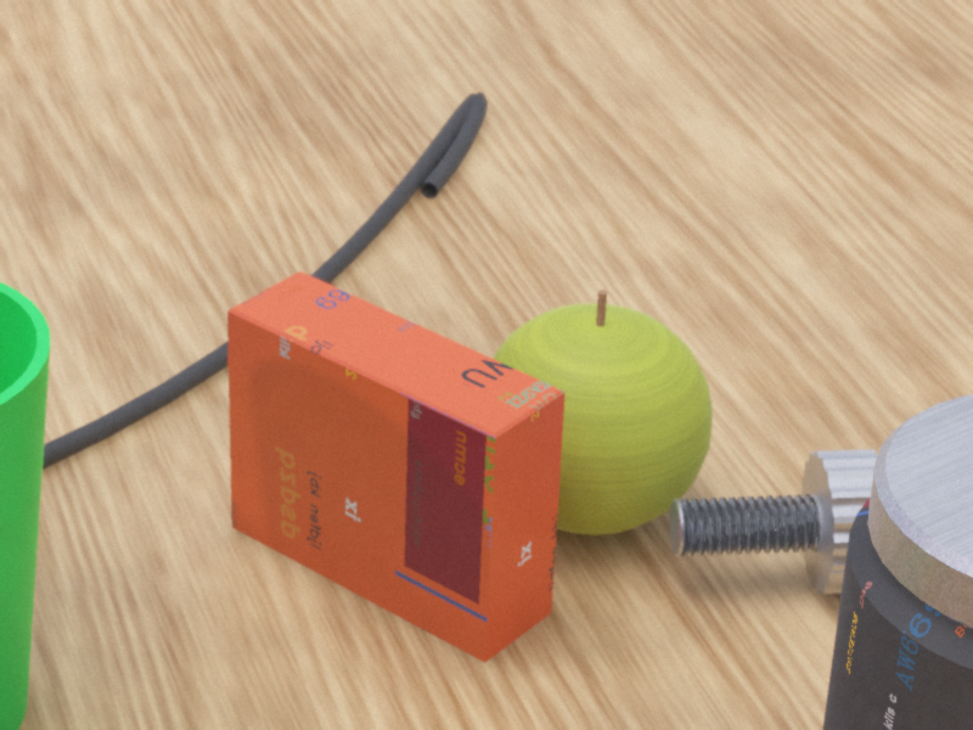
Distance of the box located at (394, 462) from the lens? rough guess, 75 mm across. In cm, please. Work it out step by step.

Actual size ≈ 9.6 cm
Endpoints: (229, 392), (555, 540)
Size in pixels = sqrt((555 - 229)^2 + (540 - 392)^2) = 358 px
Focal length ≈ 2560 px
Distance = focal length * actual size / size in pixels = 2560 * 9.6 / 358 = 68.6 cm
